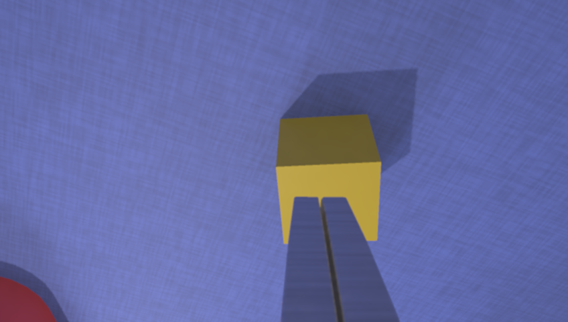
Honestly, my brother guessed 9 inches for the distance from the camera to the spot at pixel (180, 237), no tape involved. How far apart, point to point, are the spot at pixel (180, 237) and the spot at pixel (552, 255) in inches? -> Close to 8.7 inches.
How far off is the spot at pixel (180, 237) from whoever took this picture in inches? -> 10.2 inches or so.
